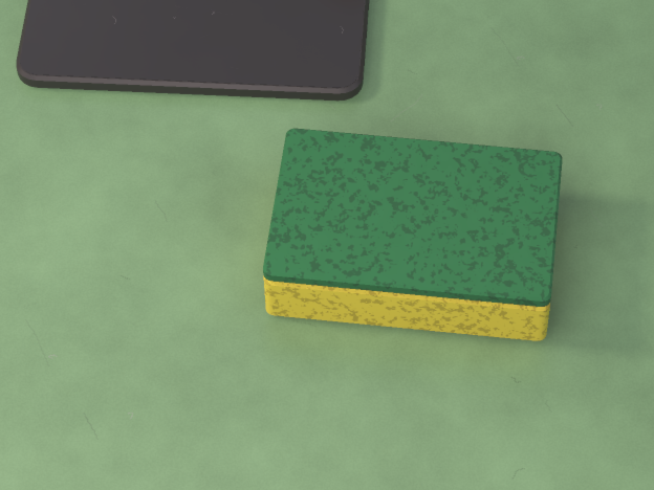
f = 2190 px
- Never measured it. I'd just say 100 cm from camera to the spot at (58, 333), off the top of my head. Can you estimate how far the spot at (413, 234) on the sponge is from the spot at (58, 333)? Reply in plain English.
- ~15 cm
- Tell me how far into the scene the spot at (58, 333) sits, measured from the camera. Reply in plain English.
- It's roughly 88.9 cm from the lens.
